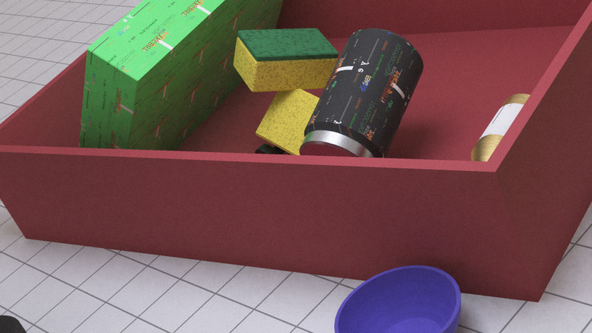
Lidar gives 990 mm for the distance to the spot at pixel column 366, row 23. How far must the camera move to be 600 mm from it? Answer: It works out to 390 mm.
